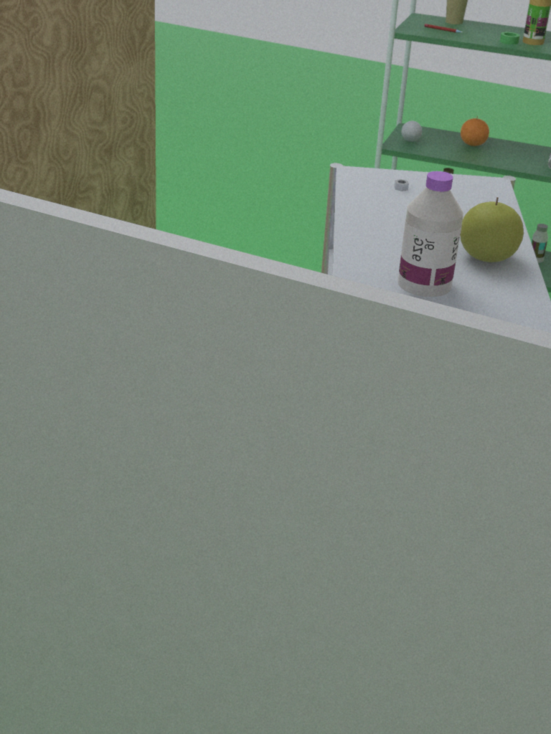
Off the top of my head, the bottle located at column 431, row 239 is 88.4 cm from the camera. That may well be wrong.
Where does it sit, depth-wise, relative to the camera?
122.9 cm

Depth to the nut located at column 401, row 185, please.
154.2 cm

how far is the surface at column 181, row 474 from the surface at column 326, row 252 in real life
88 cm

